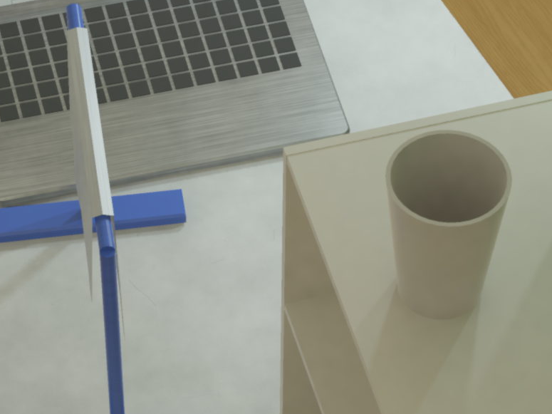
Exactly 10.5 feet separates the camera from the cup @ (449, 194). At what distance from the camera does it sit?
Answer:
10.5 feet
